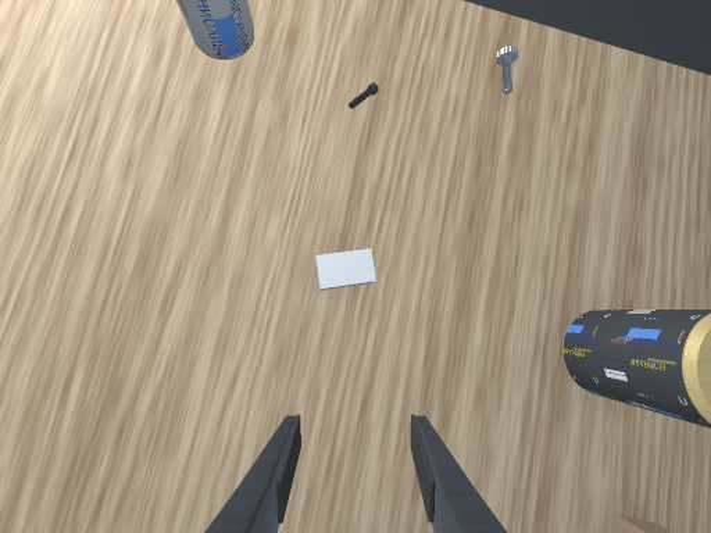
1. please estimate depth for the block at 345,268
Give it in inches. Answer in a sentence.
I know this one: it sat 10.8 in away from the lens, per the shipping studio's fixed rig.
The depth is 10.8 in.
